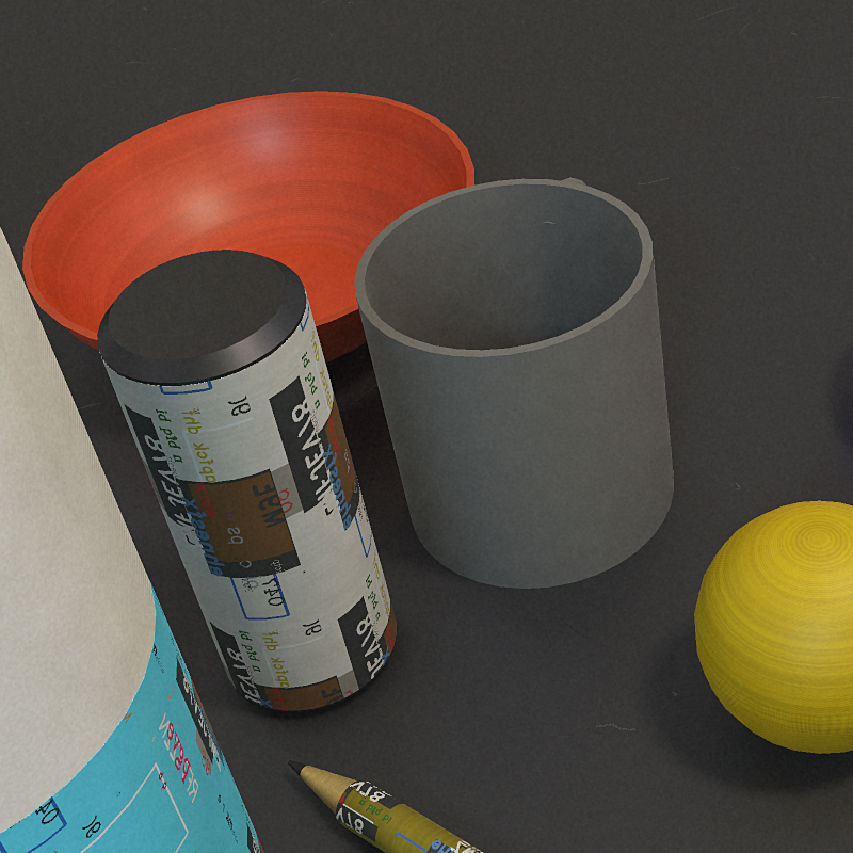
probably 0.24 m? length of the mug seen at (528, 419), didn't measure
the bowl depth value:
0.65 m.
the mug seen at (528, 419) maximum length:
0.13 m.
